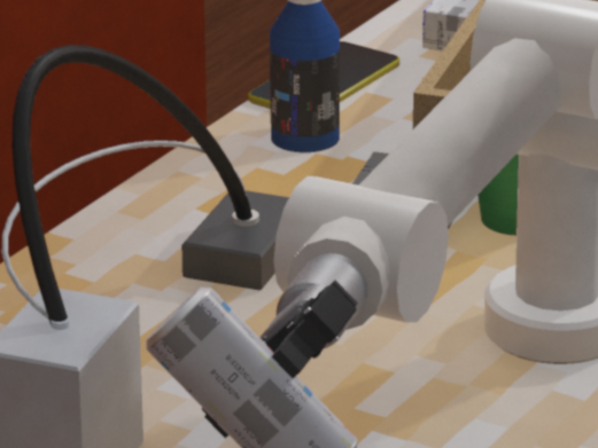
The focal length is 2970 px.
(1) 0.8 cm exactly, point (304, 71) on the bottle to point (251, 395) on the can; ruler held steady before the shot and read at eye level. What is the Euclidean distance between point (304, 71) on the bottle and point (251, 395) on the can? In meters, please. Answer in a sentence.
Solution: 0.8 cm can't be right. It looks like about 0.8 m.
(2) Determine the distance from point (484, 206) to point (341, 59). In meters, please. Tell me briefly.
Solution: About 0.35 m.
